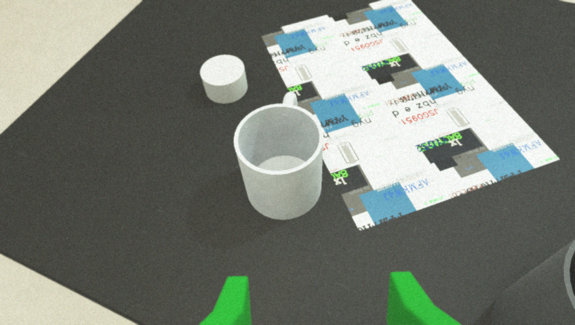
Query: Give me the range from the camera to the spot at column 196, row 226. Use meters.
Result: 0.353 meters
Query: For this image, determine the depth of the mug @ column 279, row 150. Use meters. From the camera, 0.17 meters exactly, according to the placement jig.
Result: 0.17 meters
